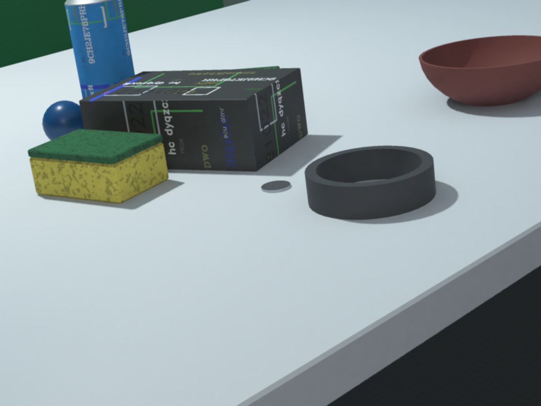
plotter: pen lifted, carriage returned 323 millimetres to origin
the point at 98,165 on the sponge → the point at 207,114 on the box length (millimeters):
99
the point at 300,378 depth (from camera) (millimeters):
527
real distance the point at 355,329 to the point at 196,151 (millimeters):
340
